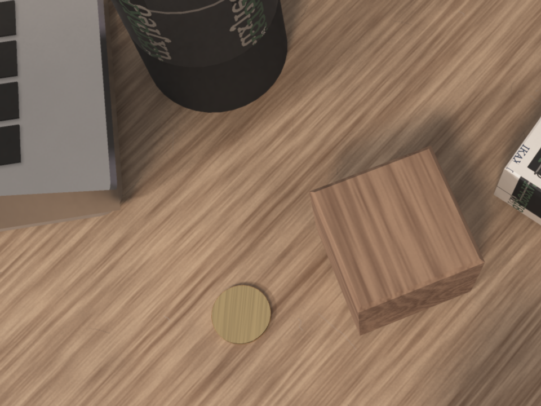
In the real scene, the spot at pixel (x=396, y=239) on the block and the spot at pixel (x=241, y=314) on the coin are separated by 74 millimetres, point to point.
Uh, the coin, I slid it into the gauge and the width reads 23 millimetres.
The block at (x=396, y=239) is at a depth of 297 millimetres.
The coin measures 23 millimetres across.
